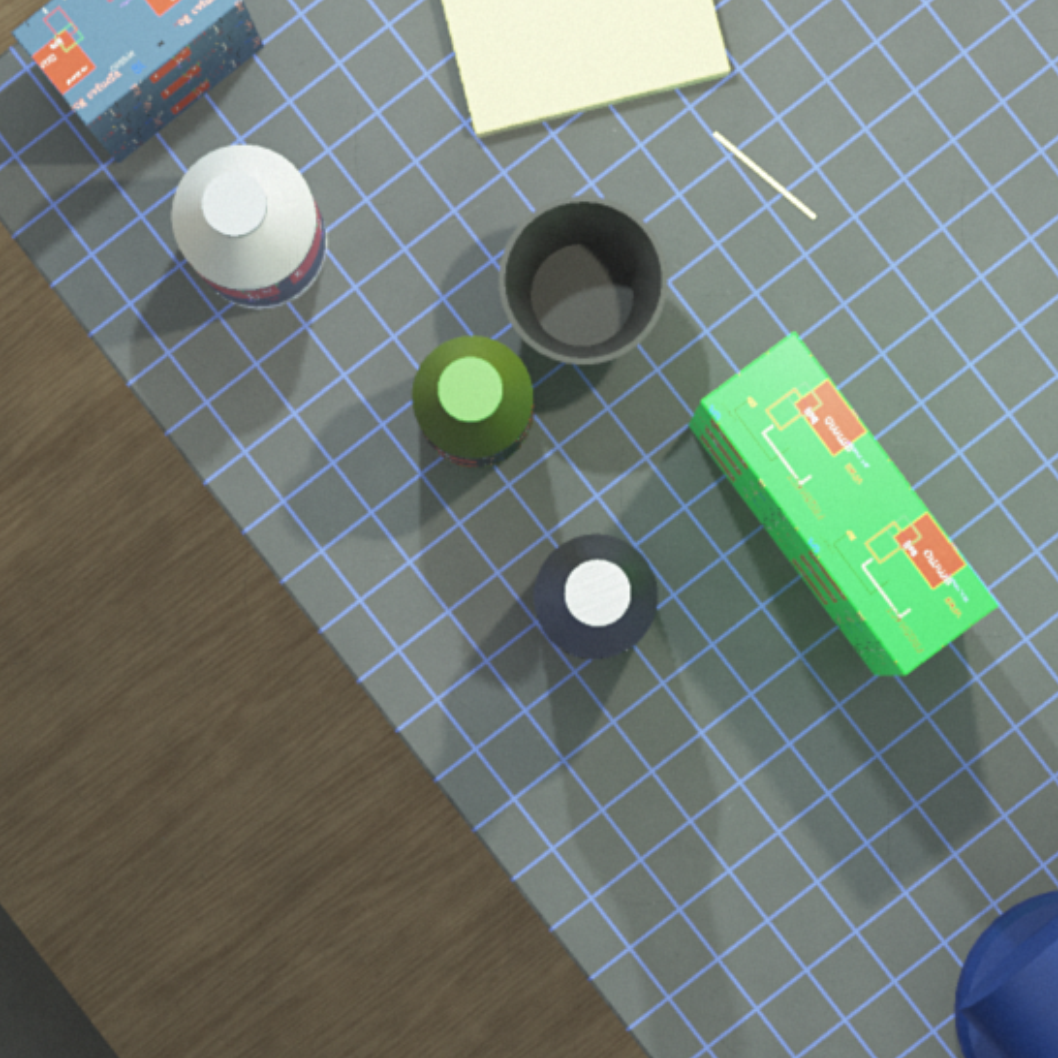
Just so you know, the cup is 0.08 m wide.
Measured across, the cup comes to 0.08 m.
